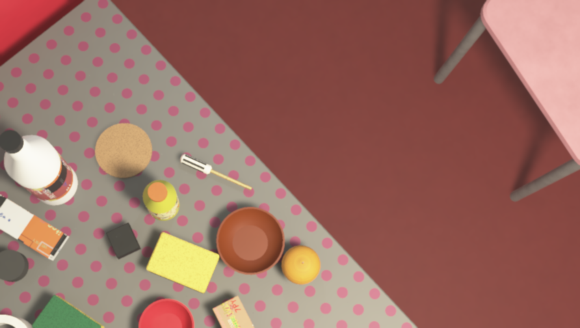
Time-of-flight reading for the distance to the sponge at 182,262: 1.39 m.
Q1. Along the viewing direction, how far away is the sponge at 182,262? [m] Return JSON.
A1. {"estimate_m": 1.39}

